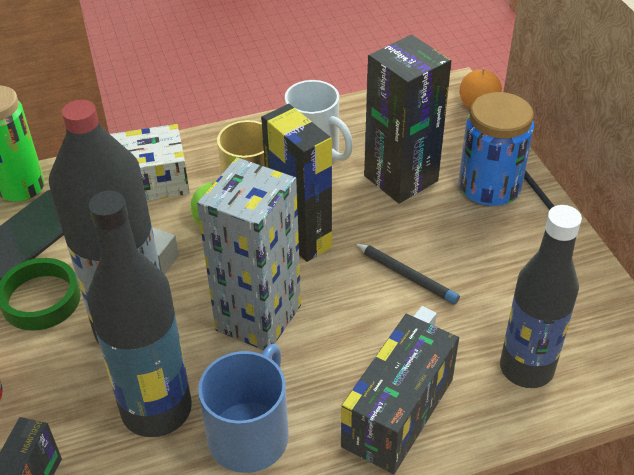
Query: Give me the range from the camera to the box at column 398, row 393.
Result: around 0.908 meters
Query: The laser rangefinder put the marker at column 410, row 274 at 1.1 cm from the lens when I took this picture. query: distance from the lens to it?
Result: That 1.1 cm doesn't fit this picture. I'd estimate 1.103 meters.
